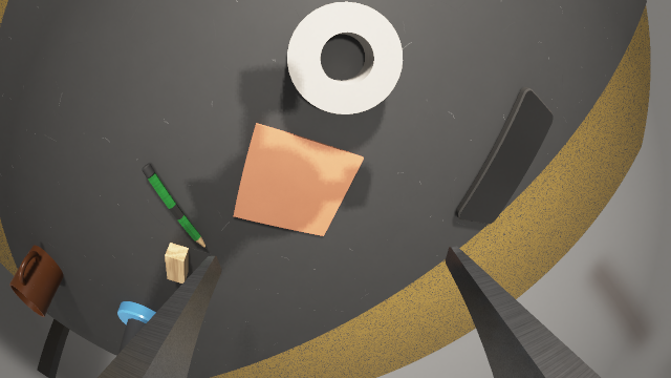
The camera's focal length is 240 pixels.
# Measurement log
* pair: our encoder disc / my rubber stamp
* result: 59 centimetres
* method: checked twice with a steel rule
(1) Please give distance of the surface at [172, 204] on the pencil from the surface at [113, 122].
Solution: approximately 8.6 centimetres
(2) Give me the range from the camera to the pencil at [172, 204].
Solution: approximately 16.8 centimetres
